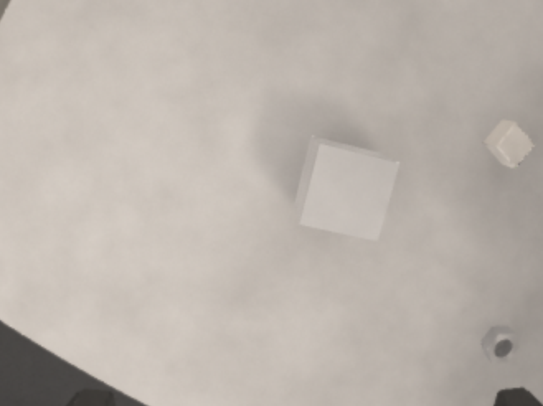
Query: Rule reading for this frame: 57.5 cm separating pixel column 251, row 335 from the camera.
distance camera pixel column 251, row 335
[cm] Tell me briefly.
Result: It's 57.5 cm away.
